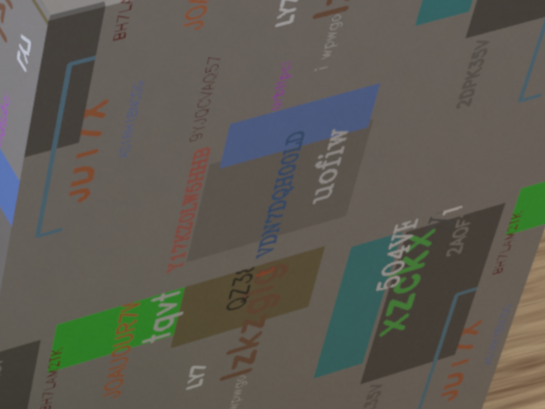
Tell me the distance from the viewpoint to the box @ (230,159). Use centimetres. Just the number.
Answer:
85.2
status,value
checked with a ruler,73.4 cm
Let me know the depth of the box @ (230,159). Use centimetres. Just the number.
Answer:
73.4
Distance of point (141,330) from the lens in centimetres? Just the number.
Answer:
76.6
